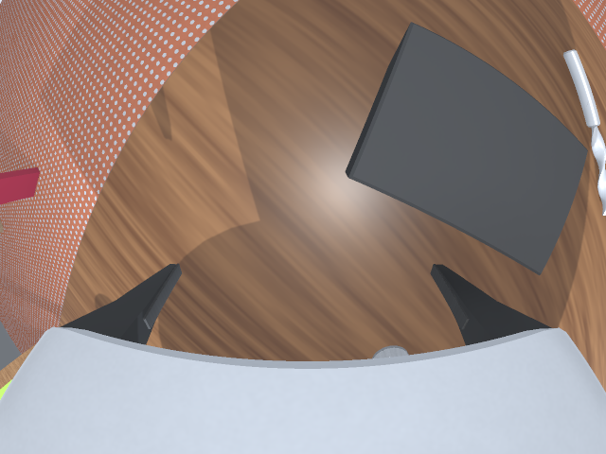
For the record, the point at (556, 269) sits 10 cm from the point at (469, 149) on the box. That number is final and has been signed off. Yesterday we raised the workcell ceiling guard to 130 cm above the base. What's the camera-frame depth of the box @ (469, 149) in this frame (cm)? 5
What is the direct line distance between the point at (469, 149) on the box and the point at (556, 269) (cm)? 10
